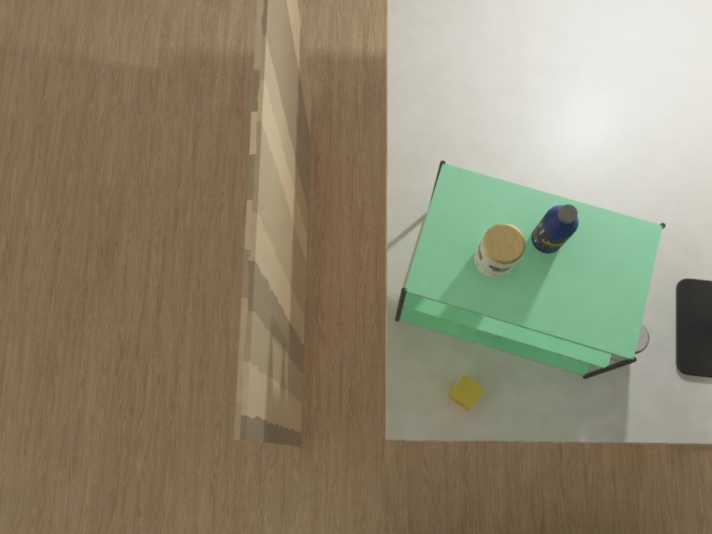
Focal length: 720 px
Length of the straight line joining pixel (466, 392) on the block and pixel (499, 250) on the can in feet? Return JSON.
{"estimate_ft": 1.4}

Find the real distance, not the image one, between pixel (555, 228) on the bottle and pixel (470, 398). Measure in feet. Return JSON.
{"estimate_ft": 1.5}

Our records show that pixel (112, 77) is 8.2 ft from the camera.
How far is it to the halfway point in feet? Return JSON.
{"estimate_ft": 4.1}

